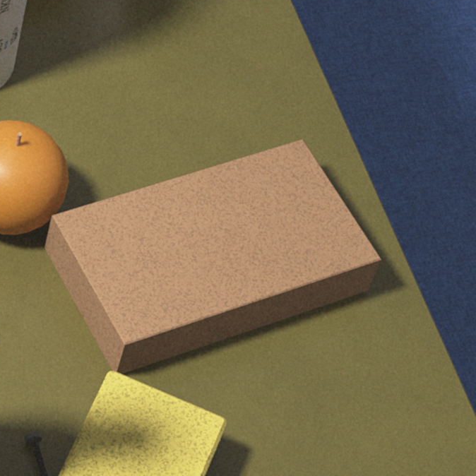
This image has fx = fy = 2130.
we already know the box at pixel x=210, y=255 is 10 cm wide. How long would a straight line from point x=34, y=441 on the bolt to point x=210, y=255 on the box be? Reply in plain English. 15 cm
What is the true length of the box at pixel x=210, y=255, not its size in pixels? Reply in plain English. It's 17 cm long.
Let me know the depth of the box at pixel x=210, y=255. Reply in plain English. The depth is 122 cm.
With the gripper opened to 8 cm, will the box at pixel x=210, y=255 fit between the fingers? No.
